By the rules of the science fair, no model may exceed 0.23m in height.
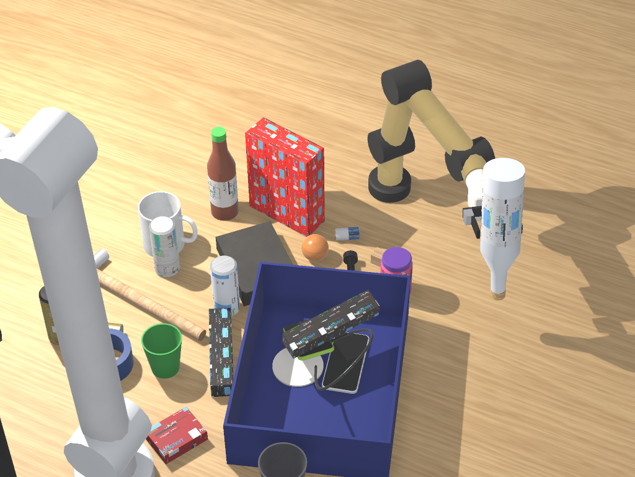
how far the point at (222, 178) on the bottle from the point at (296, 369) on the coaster 0.46m.
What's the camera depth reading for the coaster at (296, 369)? 2.76m.
